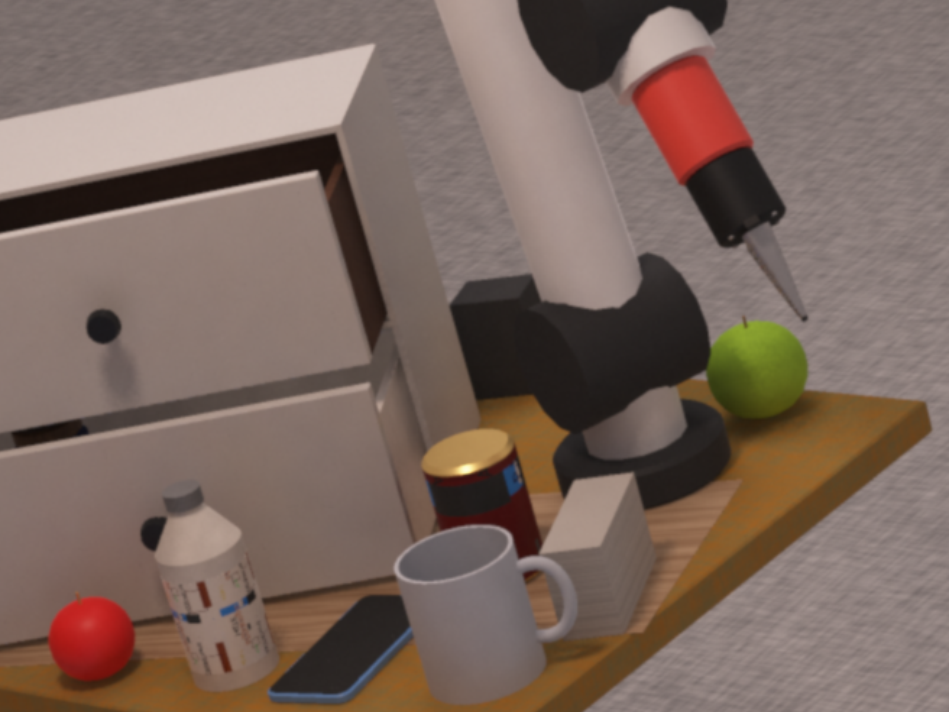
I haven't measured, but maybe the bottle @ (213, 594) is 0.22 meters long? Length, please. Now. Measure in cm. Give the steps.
Distance from the camera ≈ 324.6 cm
Endpoints: (178, 482), (241, 686)
Apparent size = √((241 − 178)² + (686 − 482)²) = 214 px
Focal length ≈ 4270 px
Real size = distance from the camera × apparent size / focal length = 324.6 × 214 / 4270 = 16.3 cm
